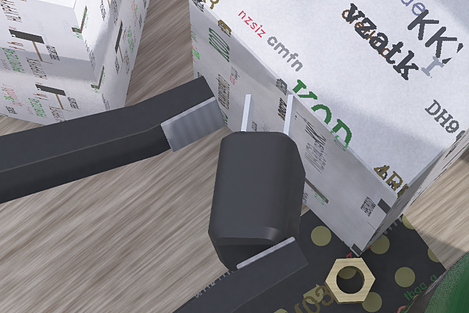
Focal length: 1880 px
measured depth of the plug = 52.8 cm.
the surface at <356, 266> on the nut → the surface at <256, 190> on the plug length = 17.5 cm.
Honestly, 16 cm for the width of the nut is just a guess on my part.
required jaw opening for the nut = 1.6 cm.
